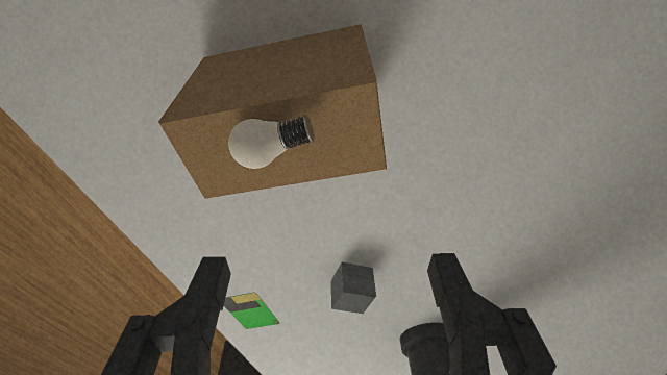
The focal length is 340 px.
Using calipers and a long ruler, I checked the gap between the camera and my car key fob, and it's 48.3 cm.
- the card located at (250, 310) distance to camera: 47.2 cm.
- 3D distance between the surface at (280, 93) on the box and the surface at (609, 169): 32.1 cm.
